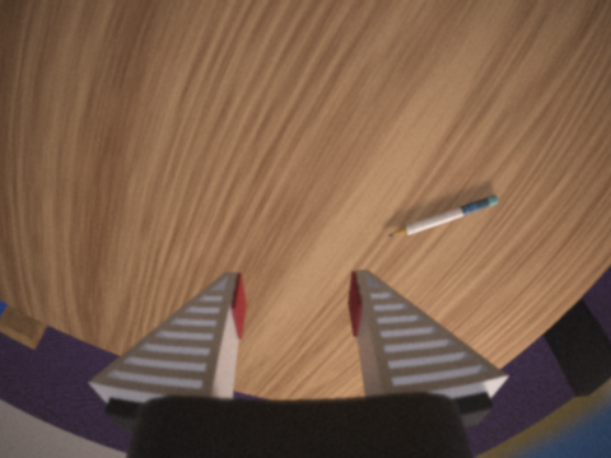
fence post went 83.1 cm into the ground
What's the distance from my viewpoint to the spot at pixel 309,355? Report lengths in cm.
Around 34.3 cm.
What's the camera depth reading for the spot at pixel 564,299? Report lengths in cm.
Around 32.6 cm.
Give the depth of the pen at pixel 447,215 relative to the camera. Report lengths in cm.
Around 23.6 cm.
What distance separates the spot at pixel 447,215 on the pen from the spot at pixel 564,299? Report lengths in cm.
Around 25.9 cm.
